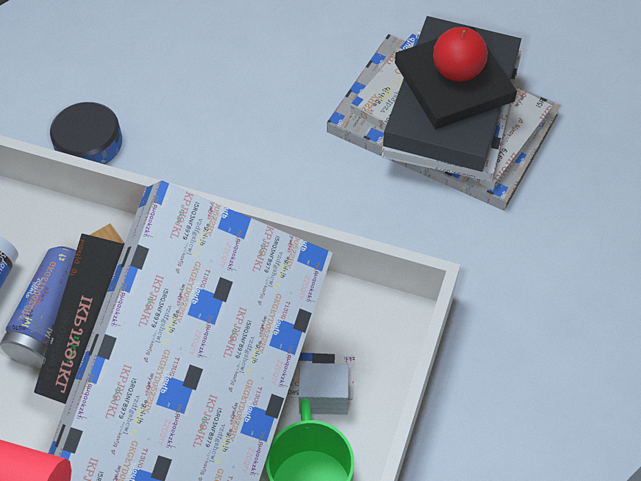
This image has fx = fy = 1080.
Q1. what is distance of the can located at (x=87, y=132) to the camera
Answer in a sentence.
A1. That's 133 centimetres.

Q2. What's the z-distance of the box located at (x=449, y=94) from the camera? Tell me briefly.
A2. 127.2 centimetres or so.

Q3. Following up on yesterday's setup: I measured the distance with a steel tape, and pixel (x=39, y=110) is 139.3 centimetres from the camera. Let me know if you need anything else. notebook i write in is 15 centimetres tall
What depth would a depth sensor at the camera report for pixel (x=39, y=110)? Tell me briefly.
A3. Depth: 139.3 centimetres.

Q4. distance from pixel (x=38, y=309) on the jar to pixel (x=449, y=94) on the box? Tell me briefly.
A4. Straight line: 52.9 centimetres.

